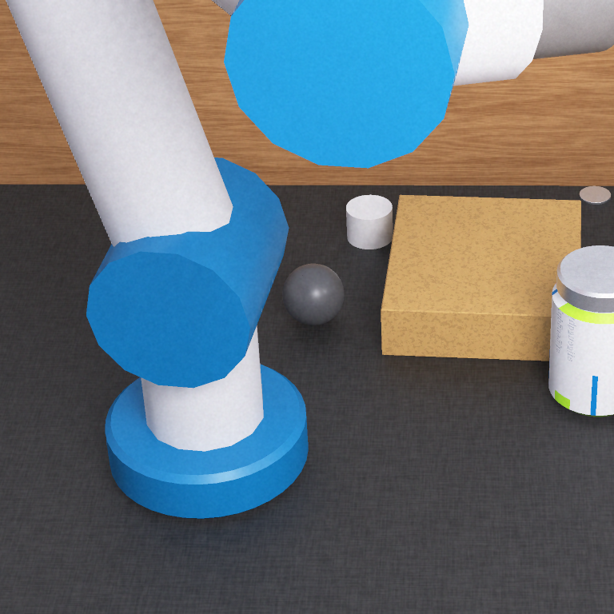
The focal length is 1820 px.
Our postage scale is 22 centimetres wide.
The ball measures 4 centimetres across.
